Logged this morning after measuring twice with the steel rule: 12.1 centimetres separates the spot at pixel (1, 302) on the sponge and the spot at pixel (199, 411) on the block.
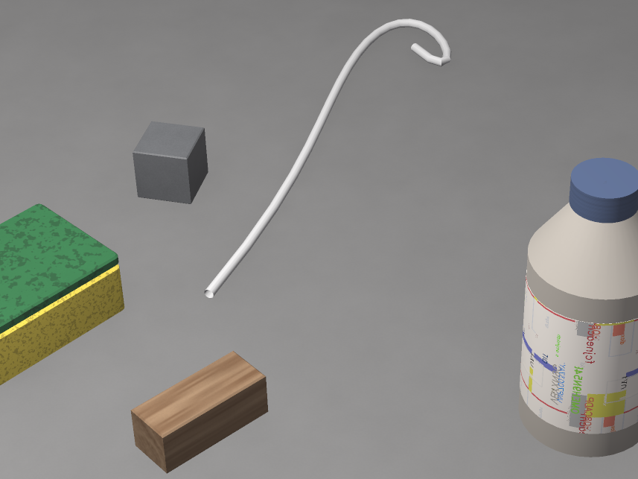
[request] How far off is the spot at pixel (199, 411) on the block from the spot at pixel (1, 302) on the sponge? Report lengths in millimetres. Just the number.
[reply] 121
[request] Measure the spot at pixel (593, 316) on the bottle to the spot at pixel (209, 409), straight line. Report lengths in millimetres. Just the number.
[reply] 182
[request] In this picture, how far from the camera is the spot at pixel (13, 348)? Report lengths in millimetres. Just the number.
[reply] 814
